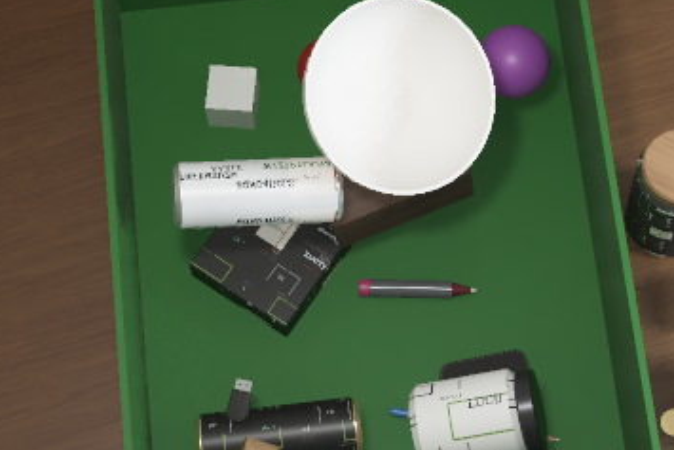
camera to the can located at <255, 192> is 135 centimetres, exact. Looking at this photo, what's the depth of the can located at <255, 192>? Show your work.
Depth = 135.0 cm (from the question)
Answer: 135.0 cm
